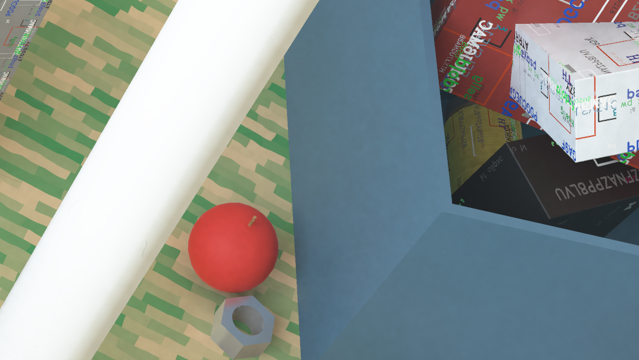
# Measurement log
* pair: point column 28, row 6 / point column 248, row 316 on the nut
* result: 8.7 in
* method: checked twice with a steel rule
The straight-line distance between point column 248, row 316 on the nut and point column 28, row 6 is 8.7 in.
